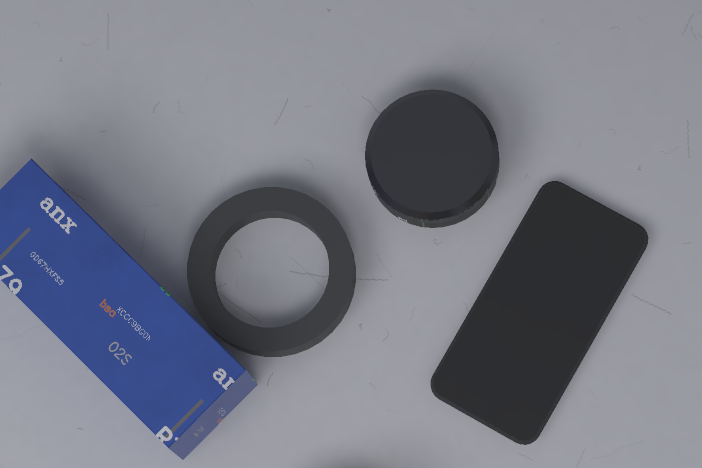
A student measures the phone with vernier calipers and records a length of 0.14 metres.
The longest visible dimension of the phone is 0.14 metres.
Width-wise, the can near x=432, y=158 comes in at 0.07 metres.
